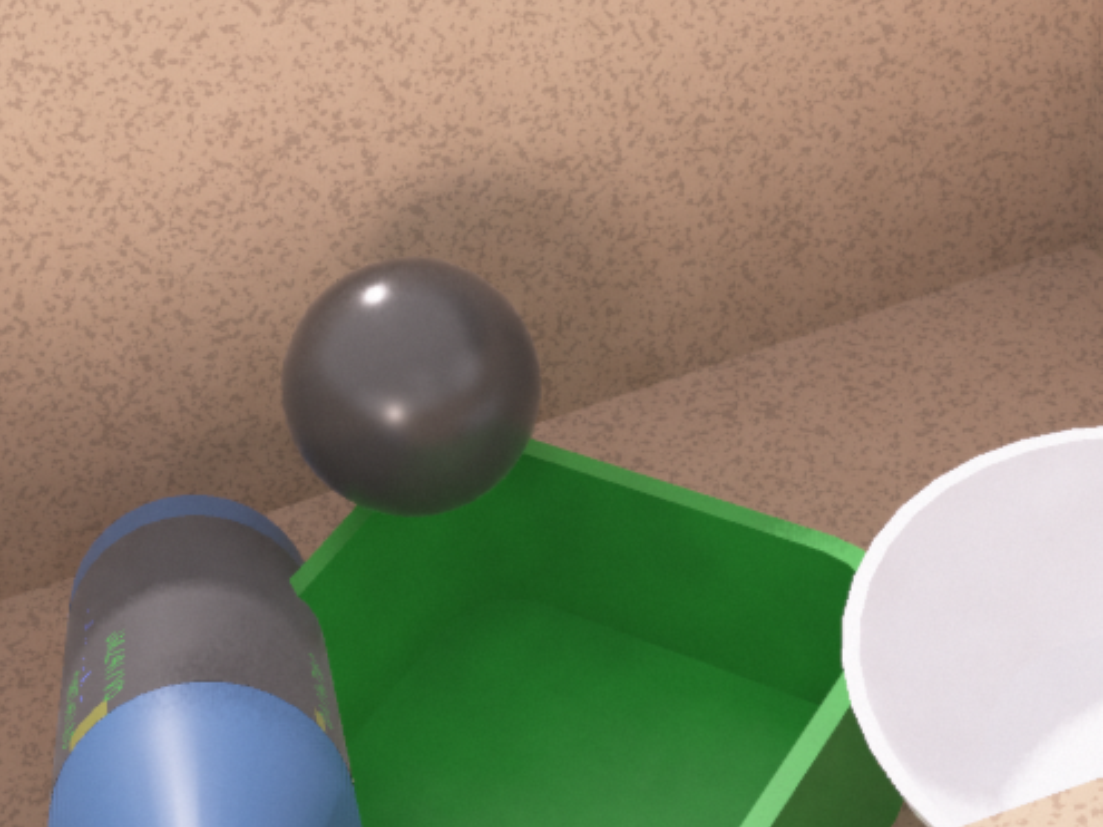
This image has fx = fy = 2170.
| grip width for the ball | 5.5 centimeters |
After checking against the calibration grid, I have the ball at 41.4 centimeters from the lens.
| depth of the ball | 41.4 centimeters |
